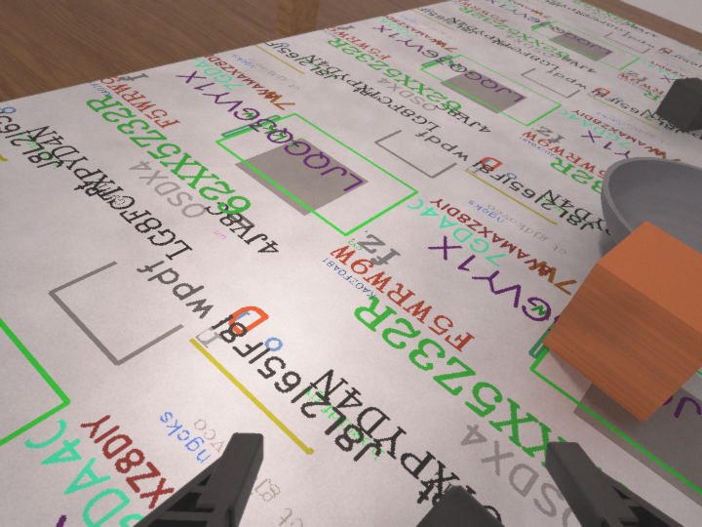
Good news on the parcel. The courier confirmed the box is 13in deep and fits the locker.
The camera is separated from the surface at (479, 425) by 8in.
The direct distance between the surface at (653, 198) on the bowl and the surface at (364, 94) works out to 7in.
